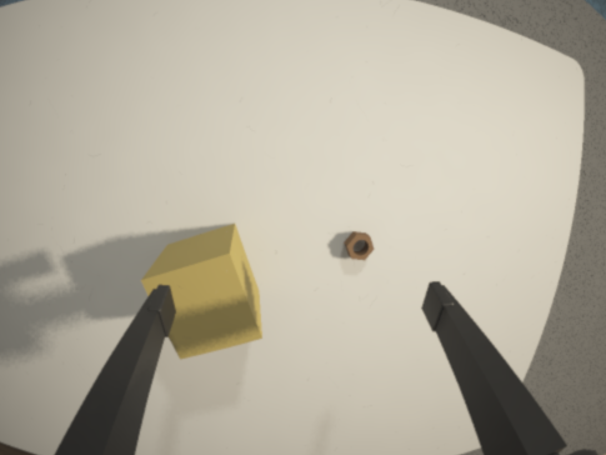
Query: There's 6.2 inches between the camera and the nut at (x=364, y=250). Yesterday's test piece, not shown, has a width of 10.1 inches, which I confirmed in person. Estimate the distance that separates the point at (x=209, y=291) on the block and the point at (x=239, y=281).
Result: Straight line: 0.4 inches.
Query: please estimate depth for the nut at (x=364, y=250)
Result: Depth: 6.2 inches.
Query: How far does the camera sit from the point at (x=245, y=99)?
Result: 5.3 inches from the camera.
